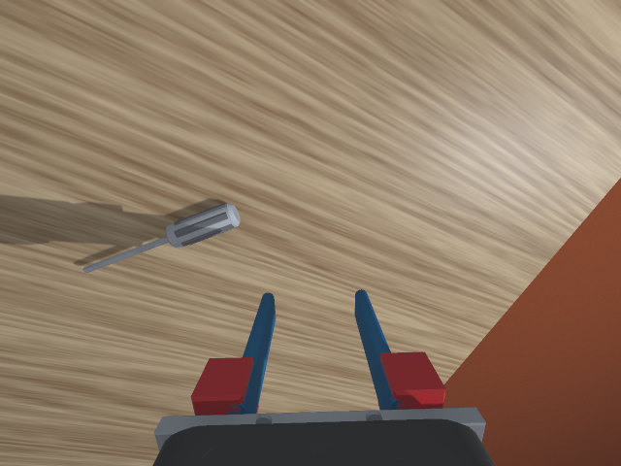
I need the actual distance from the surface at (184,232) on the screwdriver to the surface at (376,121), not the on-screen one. 18.6 centimeters
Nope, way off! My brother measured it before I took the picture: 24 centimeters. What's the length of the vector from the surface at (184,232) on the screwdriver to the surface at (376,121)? 24 centimeters
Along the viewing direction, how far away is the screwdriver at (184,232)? 27.6 centimeters
